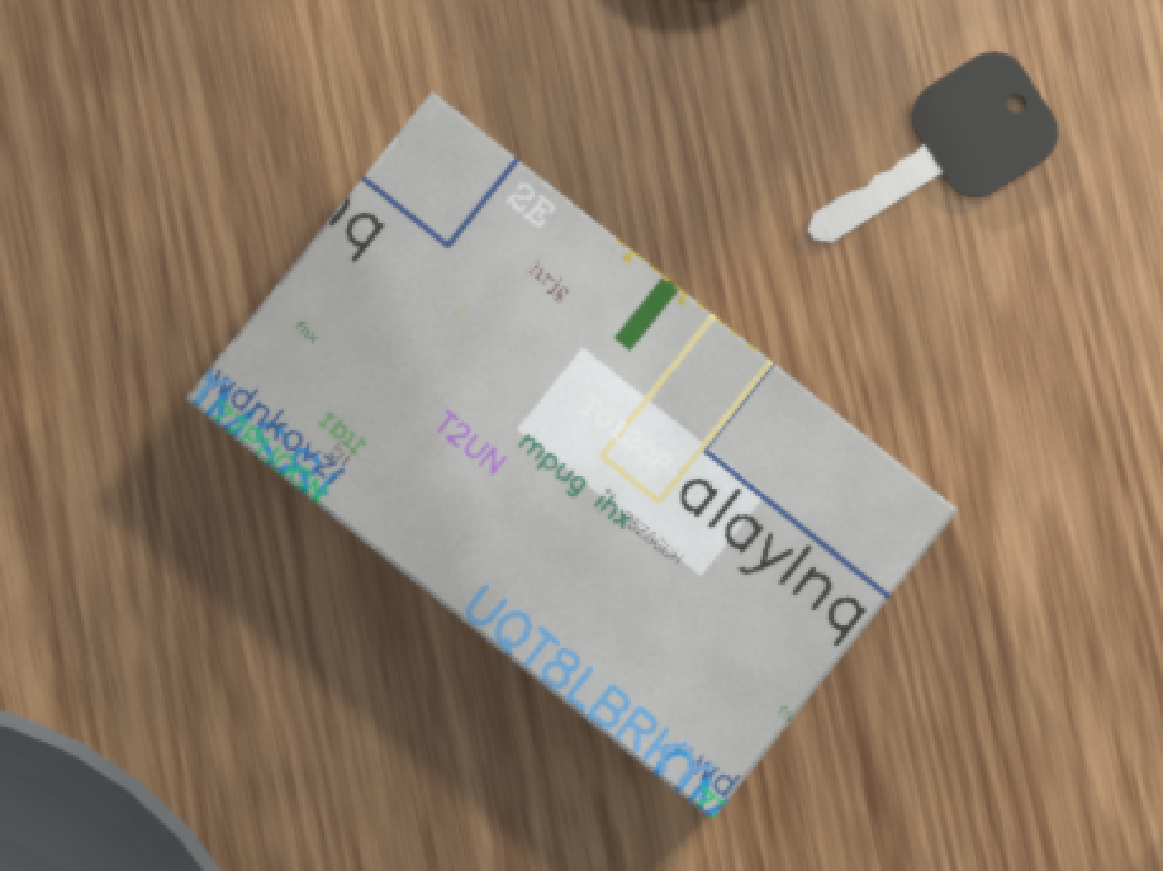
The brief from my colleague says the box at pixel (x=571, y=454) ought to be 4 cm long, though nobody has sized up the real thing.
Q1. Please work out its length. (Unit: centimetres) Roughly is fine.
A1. About 14 cm.

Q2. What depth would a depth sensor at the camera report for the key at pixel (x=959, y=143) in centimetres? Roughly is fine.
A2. About 181 cm.

